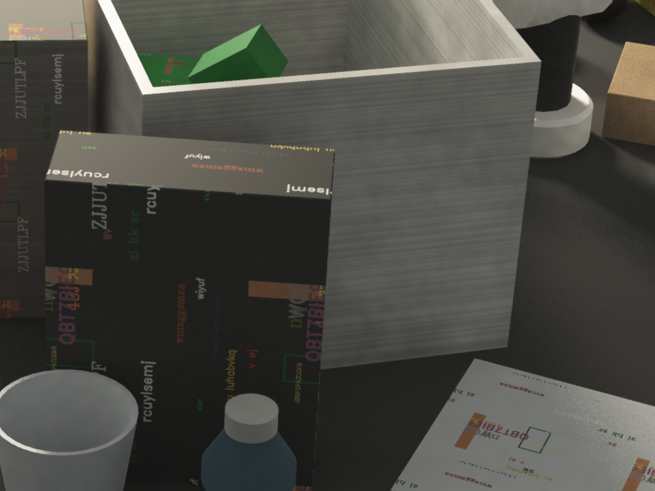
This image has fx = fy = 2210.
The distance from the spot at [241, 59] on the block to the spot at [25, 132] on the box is 0.15 m.
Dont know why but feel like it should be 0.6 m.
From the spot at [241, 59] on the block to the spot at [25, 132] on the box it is 0.15 m.
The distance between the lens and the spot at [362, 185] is 1.42 m.
